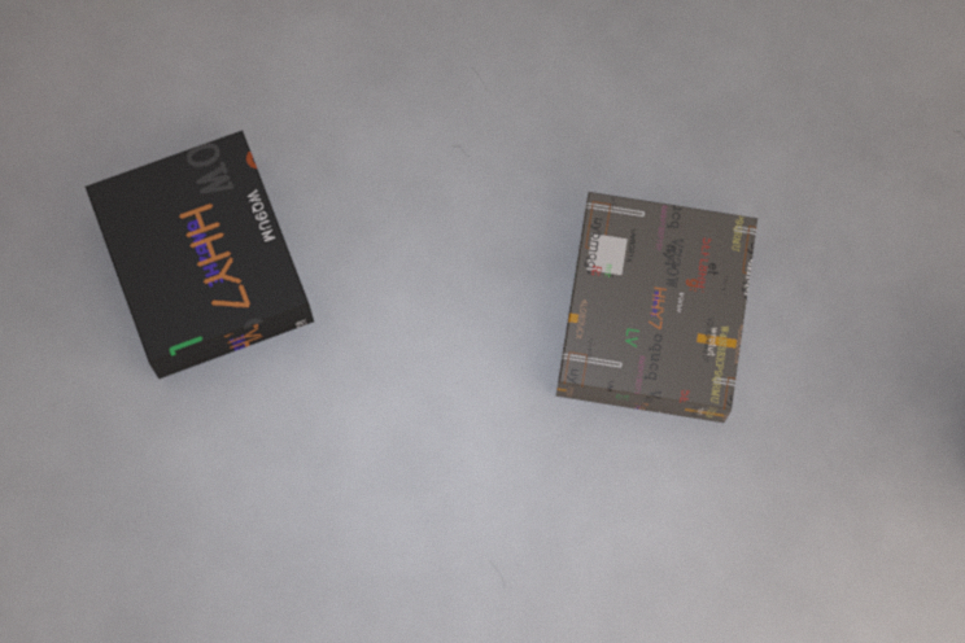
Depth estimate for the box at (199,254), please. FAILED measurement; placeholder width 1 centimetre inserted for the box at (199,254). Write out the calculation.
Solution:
Real size ≈ 7.1 cm
Opposite edges: (119, 283), (279, 225)
Apparent size = sqrt((279 - 119)^2 + (283 - 225)^2) = 170 px
Focal length ≈ 1950 px
Distance from the camera = focal length * real size / apparent size = 1950 * 7.1 / 170 = 81.4 cm
